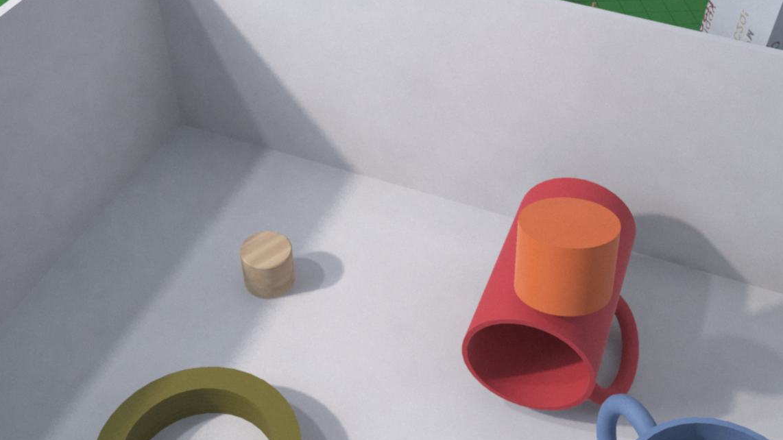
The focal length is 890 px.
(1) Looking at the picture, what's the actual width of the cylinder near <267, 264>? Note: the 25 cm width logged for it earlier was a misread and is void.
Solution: about 3 cm
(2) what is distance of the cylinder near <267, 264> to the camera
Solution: about 52.8 cm
